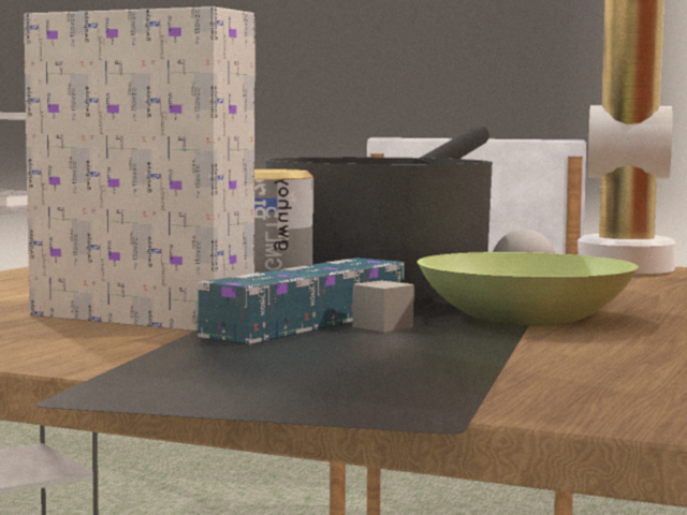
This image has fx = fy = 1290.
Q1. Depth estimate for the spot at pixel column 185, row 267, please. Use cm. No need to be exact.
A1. about 92 cm

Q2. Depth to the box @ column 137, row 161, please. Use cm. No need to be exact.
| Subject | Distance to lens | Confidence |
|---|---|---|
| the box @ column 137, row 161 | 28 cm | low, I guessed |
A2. about 93 cm

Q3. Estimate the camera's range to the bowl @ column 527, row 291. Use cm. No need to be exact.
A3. about 92 cm

